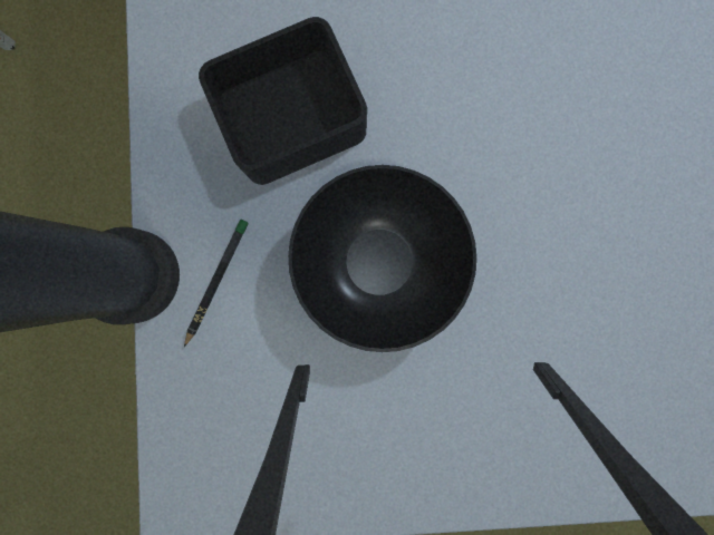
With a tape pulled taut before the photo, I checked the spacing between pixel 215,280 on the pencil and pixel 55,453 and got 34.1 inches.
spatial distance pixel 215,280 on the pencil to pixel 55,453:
34.1 inches
